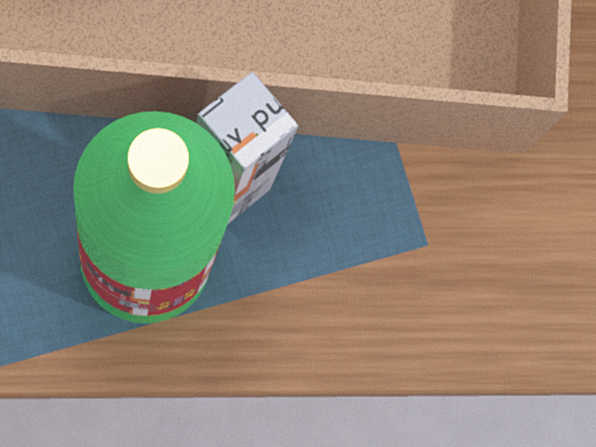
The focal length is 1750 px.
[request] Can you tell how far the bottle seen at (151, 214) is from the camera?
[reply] 915 millimeters
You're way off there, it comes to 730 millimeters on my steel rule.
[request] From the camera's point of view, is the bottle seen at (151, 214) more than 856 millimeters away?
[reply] No
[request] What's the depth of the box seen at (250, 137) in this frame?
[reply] 811 millimeters
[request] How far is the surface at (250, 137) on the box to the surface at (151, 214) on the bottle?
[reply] 97 millimeters
